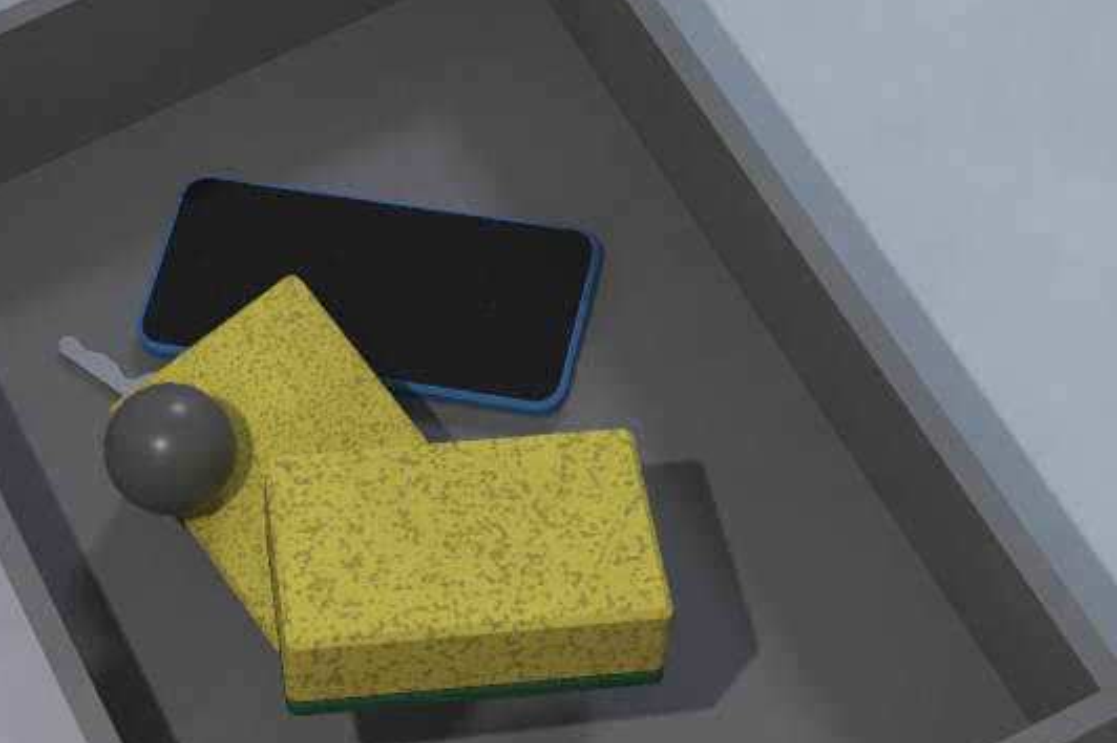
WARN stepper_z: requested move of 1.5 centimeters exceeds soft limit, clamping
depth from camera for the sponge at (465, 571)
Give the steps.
Real size ≈ 7.5 cm
Endpoints: (457, 442), (480, 699)
Size in pixels = √((480 - 457)² + (699 - 442)²) = 258 px
Focal length ≈ 2880 px
Depth = focal length × real size / size in pixels = 2880 × 7.5 / 258 = 83.7 cm
